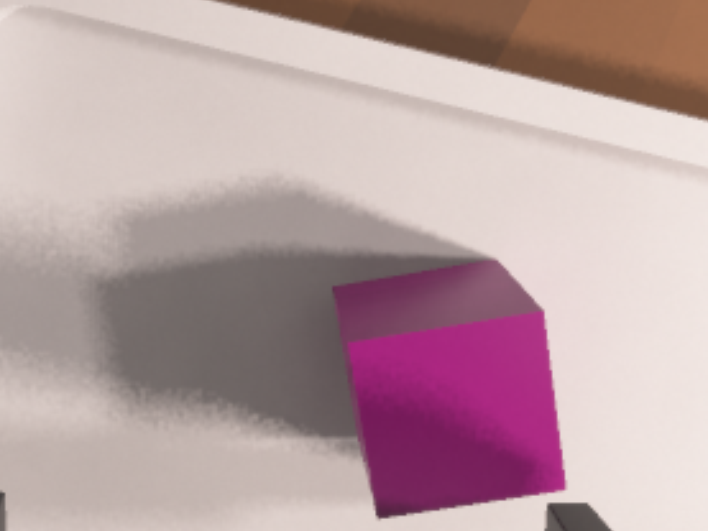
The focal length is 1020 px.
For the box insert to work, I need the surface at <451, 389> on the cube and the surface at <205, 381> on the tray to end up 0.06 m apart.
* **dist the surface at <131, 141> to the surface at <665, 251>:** 0.1 m
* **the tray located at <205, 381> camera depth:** 0.196 m
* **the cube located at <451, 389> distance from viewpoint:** 0.168 m
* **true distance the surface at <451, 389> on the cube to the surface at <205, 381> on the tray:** 0.052 m
